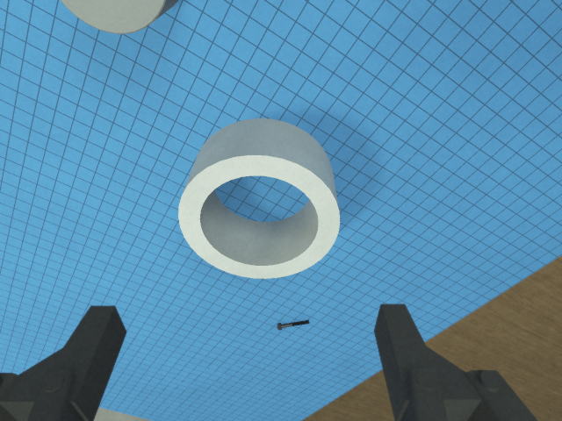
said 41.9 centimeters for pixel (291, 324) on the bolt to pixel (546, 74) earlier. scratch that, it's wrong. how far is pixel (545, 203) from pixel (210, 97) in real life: 26 centimeters
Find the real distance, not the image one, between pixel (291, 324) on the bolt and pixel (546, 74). 29.3 centimeters
